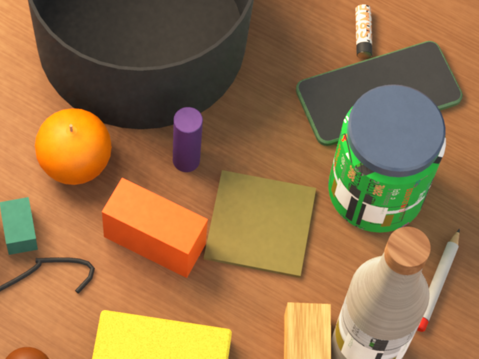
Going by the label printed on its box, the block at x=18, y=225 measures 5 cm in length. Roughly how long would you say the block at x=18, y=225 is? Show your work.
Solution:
Physical size = 5.0 cm (as stated)
No estimate is needed, so the answer is 5.0 cm.
